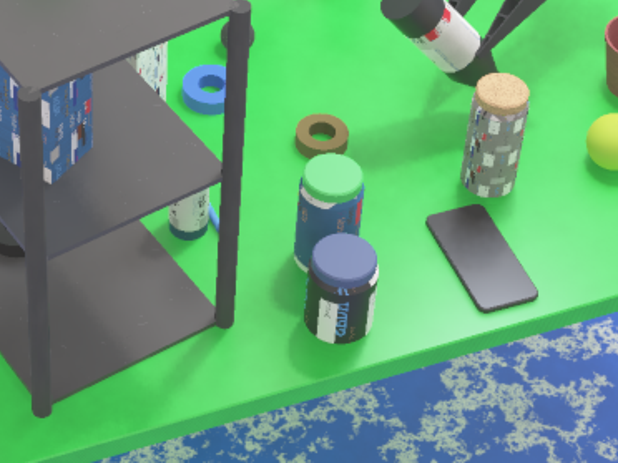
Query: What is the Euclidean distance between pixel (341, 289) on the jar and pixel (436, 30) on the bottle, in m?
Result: 0.35 m
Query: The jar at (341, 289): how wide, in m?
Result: 0.07 m
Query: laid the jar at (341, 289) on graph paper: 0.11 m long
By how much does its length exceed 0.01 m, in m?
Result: 0.1 m
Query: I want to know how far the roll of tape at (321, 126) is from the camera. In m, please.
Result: 2.25 m
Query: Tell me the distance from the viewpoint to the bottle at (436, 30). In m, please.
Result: 2.14 m
